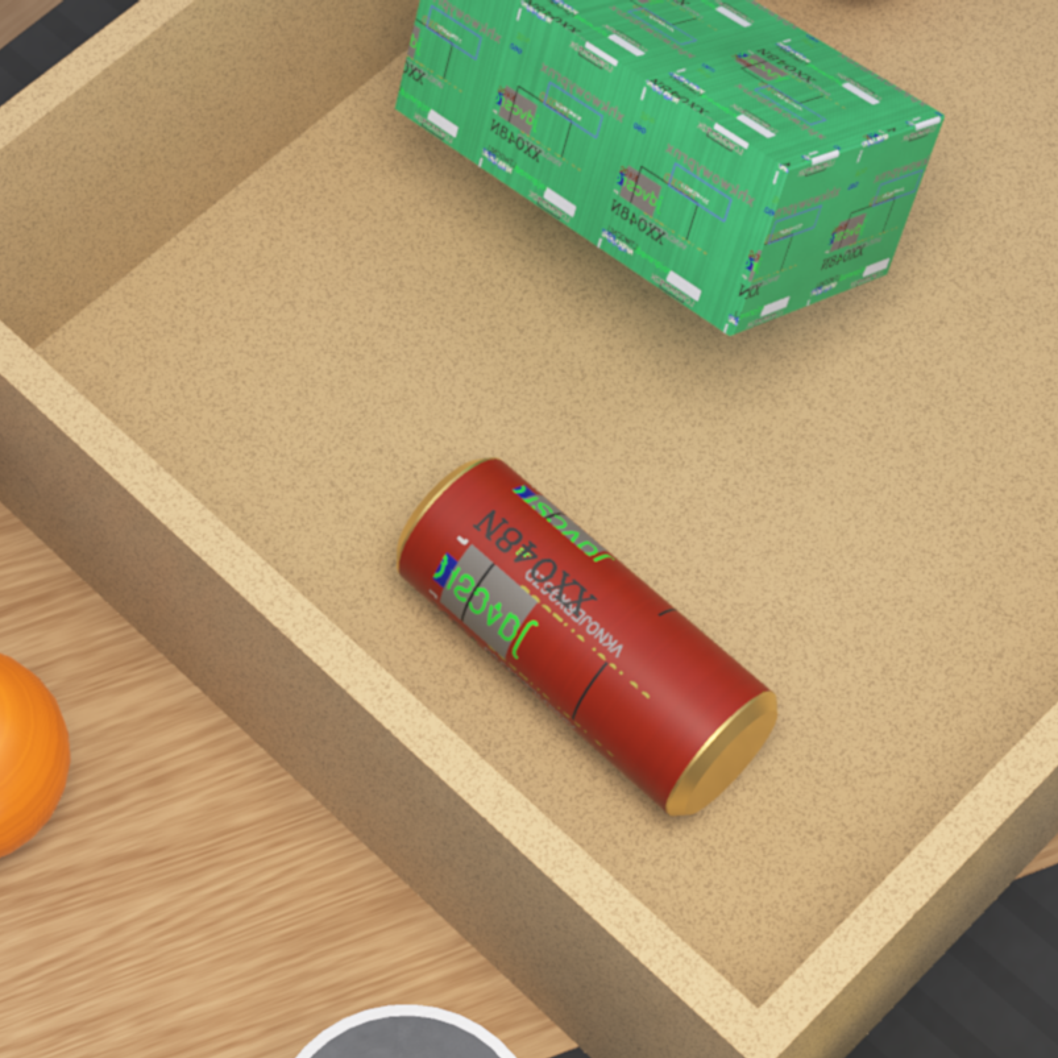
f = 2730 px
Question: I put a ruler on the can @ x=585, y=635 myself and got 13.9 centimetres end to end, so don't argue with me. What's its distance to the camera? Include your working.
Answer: Real span: about 13.9 cm (as stated)
Endpoints: (426, 495), (741, 771)
Span in pixels = sqrt((741 - 426)^2 + (771 - 495)^2) = 419 px
Distance = focal length * real span / span in pixels = 2730 * 13.9 / 419 = 90.6 cm
